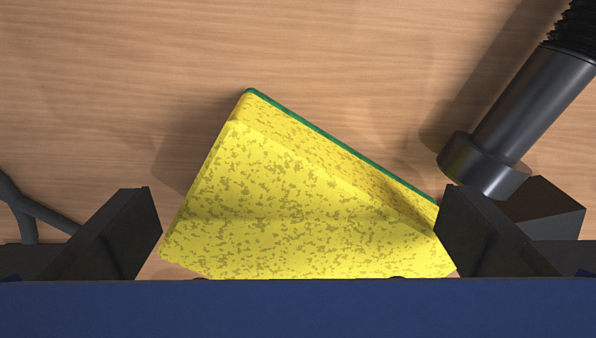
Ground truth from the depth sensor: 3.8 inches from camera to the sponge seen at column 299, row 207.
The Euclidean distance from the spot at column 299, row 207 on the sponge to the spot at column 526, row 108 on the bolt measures 3.3 inches.
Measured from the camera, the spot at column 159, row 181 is 5.4 inches away.
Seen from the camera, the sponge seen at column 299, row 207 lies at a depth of 3.8 inches.
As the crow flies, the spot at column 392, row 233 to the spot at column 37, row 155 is 6.4 inches.
